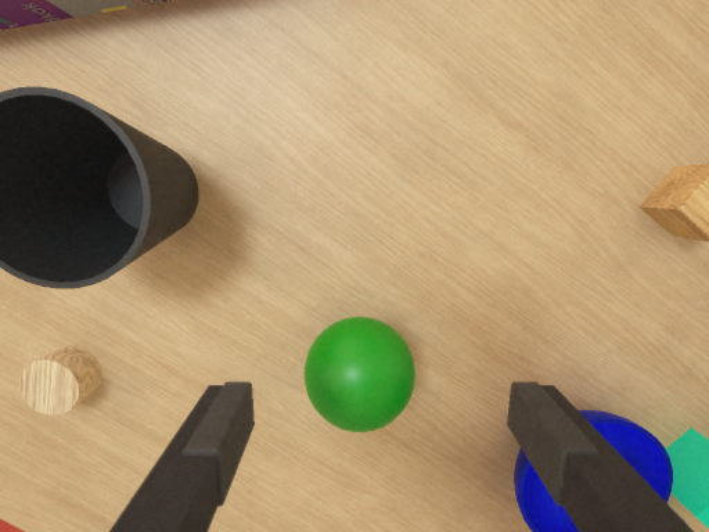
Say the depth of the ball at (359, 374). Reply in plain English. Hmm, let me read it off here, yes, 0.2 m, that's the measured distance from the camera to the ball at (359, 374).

The range from the camera to the ball at (359, 374) is 0.2 m.

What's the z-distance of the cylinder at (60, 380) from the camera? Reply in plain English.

The depth of the cylinder at (60, 380) is 0.242 m.

